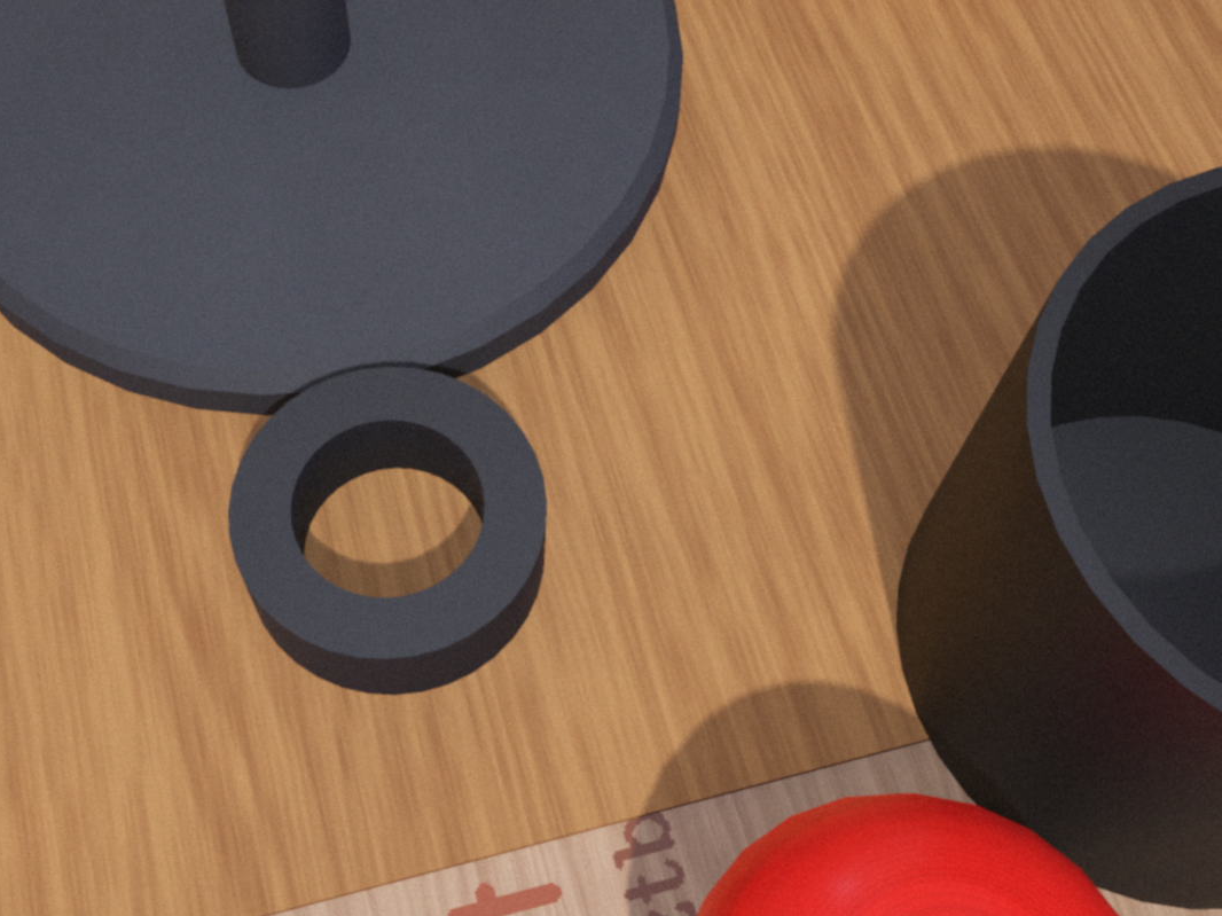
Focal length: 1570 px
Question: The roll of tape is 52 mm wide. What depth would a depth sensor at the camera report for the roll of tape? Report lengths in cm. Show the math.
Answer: Actual size ≈ 5.2 cm (your figure)
Edge pixels: (229, 530), (545, 530)
Size in the image = 545 − 229 = 316 px
Depth = focal length × actual size / size in the image = 1570 × 5.2 / 316 = 25.8 cm
